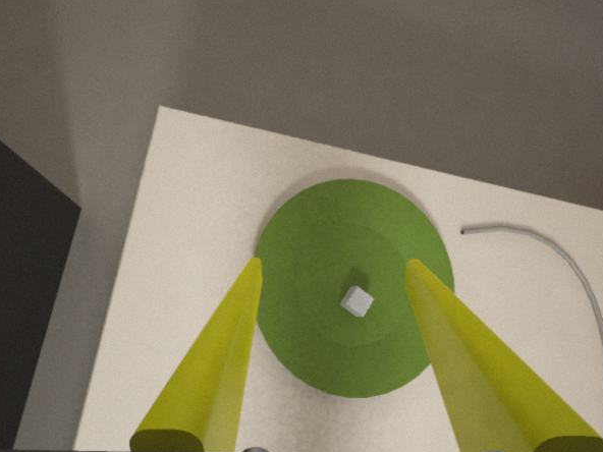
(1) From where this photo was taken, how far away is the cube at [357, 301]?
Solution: 39.5 cm
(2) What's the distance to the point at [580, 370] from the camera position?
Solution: 47.1 cm
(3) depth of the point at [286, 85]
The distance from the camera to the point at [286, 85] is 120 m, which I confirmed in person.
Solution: It looks closer to 124 cm, so I'd double-check that 120 m.
